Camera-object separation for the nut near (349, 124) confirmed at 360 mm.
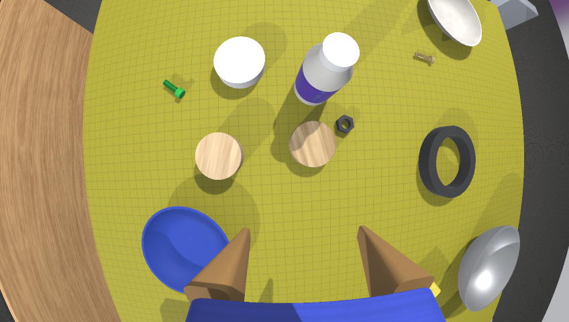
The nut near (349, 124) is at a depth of 360 mm.
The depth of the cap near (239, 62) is 321 mm.
